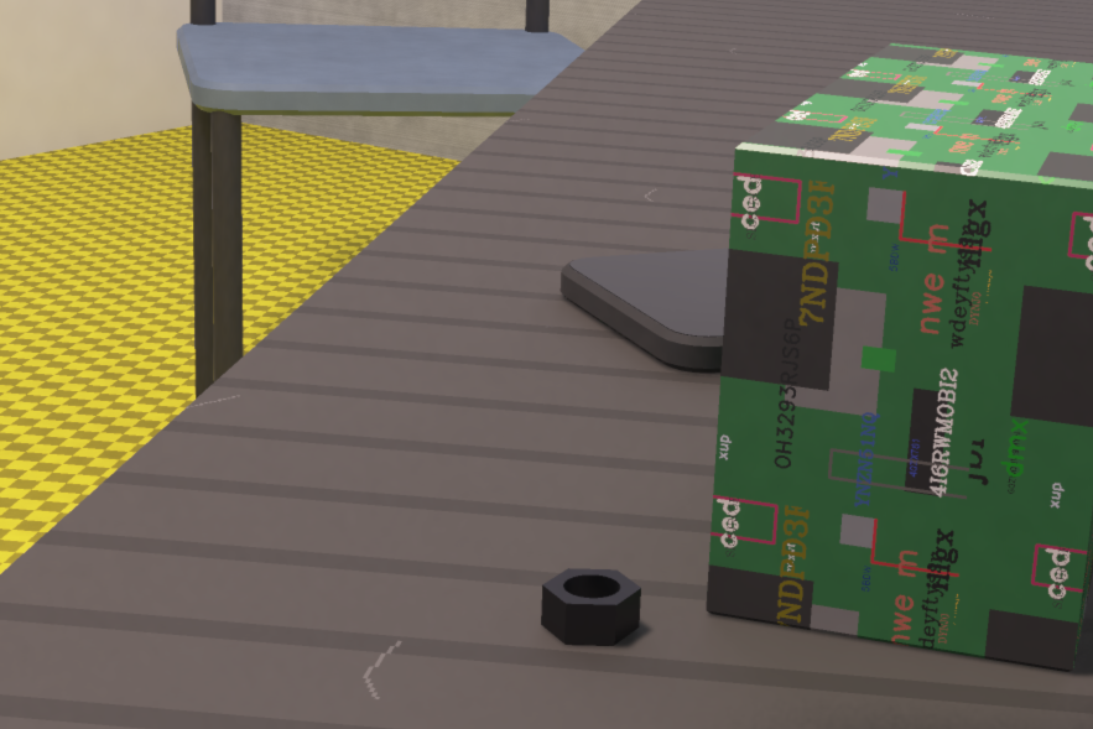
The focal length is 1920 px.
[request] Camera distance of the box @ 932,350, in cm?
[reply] About 27.9 cm
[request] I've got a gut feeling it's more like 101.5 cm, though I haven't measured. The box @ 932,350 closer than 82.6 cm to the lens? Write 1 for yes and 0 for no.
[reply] 1
